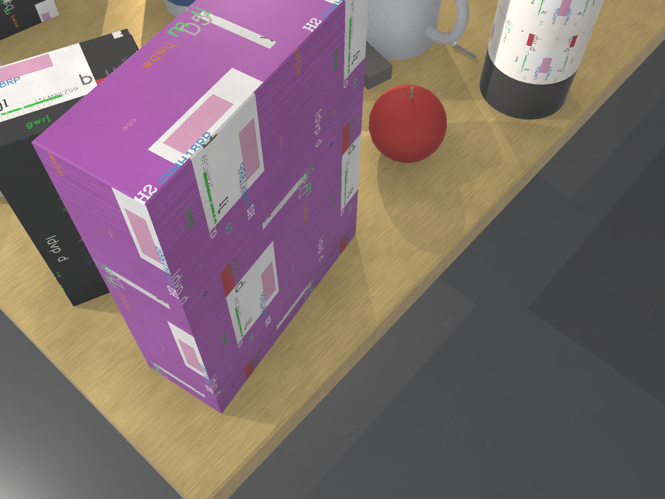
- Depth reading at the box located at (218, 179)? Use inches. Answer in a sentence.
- It's 12 inches away.
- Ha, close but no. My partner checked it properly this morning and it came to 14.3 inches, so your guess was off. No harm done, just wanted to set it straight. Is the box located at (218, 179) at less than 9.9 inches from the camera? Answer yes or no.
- no
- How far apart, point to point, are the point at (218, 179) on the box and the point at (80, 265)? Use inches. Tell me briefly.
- 9.4 inches
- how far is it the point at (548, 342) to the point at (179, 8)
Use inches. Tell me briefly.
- Straight line: 44.4 inches.
